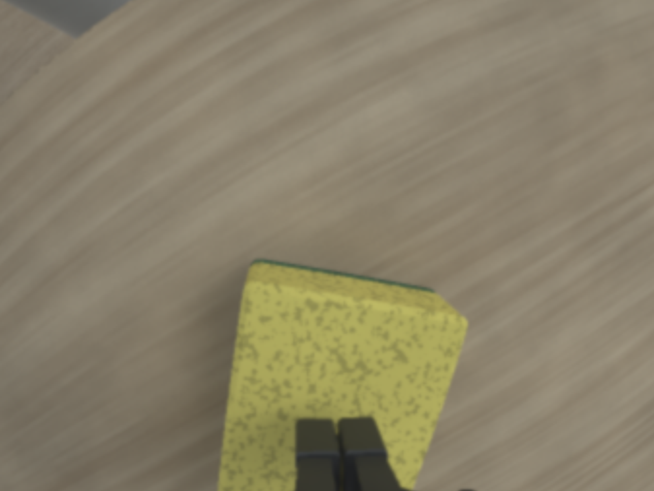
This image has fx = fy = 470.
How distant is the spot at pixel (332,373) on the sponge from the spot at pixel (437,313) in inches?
around 1.4 in
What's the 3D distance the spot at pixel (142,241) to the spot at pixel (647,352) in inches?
around 9.1 in
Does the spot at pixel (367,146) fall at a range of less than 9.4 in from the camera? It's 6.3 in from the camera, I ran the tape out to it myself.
yes
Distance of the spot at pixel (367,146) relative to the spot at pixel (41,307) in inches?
around 5.4 in
